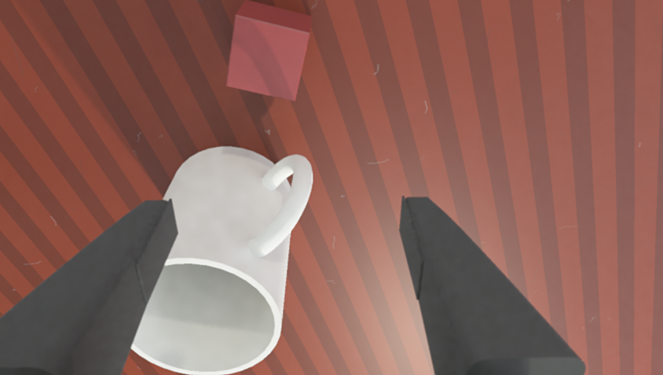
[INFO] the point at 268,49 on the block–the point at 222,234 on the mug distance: 4 inches
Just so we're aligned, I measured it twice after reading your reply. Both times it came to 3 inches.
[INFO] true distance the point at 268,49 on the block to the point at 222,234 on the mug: 3 inches
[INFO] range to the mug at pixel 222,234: 8 inches
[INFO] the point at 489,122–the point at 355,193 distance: 3 inches
